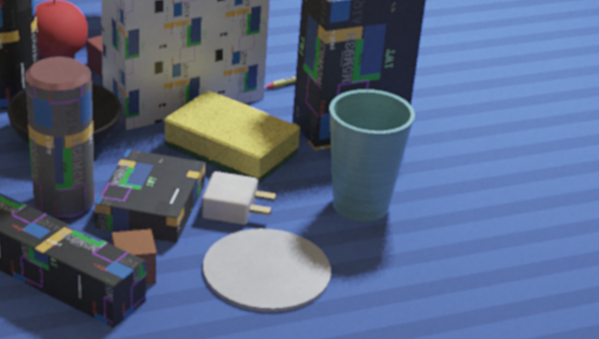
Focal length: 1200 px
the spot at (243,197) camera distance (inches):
40.5
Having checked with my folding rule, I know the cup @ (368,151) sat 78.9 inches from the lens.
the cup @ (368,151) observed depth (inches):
78.9
